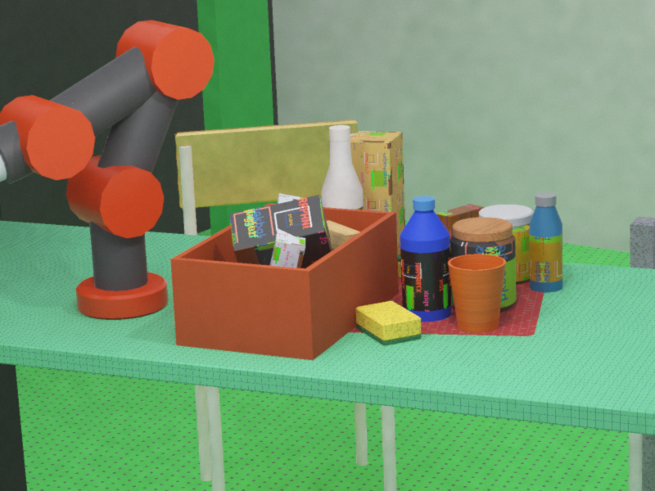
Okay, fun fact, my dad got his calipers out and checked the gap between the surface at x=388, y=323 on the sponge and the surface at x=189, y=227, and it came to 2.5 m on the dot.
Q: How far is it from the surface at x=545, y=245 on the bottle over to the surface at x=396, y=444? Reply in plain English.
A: It comes to 2.7 m.
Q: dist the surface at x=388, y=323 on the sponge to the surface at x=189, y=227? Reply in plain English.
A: Straight line: 2.5 m.
